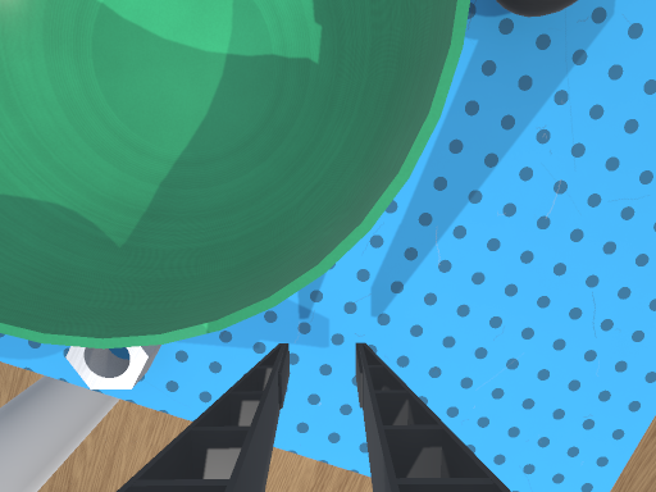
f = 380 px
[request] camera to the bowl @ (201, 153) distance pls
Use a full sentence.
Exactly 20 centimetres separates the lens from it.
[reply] The camera is separated from the bowl @ (201, 153) by 20 centimetres.
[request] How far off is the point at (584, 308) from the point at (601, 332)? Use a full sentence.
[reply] The segment joining the point at (601, 332) and the point at (584, 308) has a length of 2 centimetres.
